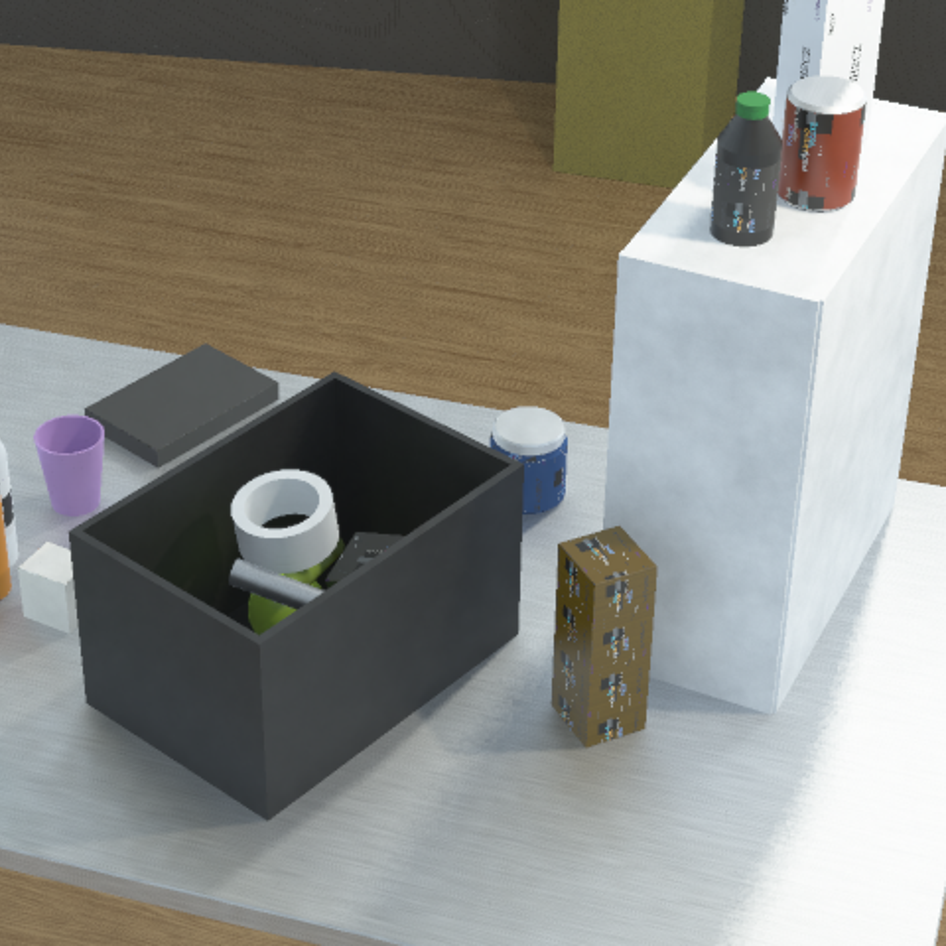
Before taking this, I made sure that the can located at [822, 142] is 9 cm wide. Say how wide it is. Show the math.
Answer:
Physical span ≈ 9.0 cm (given)
There's nothing to calculate: the width is 9.0 cm.
